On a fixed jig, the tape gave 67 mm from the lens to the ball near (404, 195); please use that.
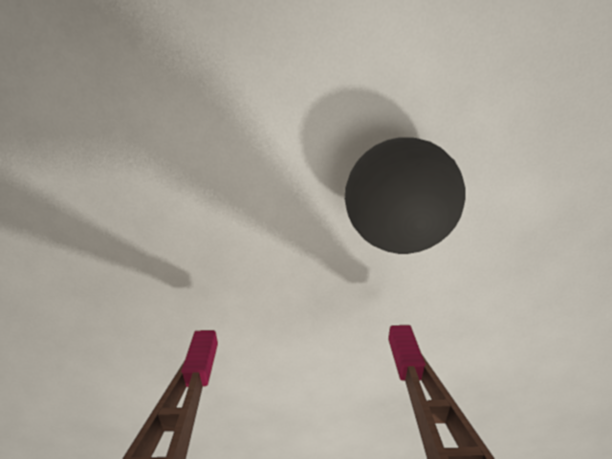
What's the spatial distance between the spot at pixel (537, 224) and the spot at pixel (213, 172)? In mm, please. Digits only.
90
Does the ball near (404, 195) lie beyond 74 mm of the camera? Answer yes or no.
No
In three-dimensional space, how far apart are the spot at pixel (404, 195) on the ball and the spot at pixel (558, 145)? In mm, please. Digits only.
51
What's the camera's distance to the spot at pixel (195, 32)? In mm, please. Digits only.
73
